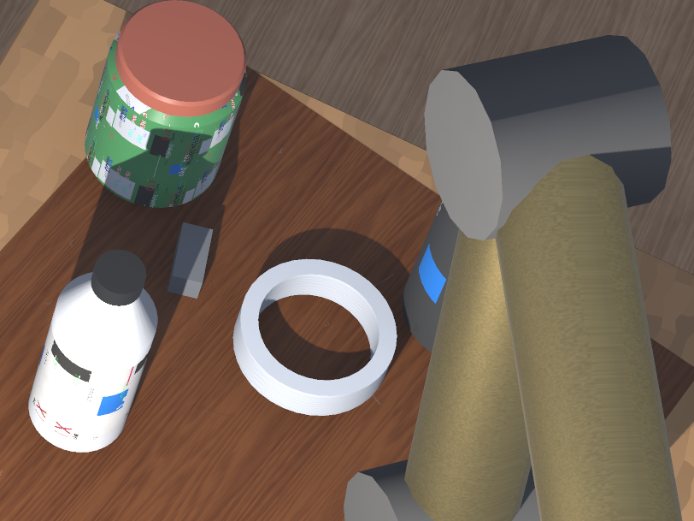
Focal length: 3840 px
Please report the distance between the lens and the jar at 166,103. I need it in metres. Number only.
2.31
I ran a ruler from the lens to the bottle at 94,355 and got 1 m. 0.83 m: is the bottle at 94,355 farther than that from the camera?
yes
